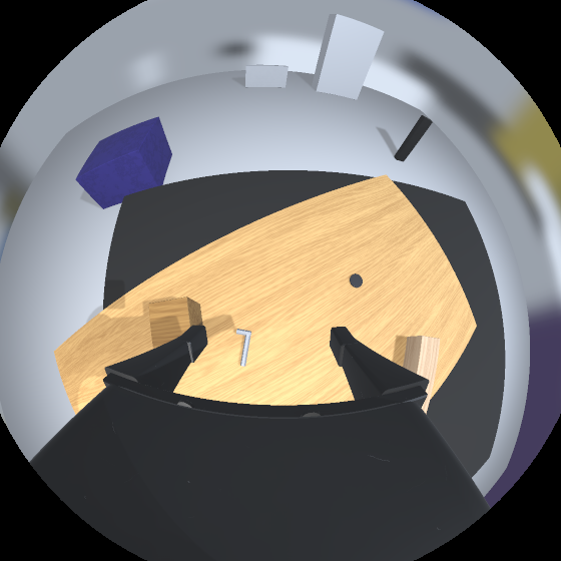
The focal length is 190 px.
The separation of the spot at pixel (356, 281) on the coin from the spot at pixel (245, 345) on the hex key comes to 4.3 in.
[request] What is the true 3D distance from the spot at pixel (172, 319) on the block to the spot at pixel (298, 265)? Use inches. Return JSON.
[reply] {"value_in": 4.2}
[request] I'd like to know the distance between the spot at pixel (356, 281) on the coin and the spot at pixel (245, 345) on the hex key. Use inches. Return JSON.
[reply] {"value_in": 4.3}
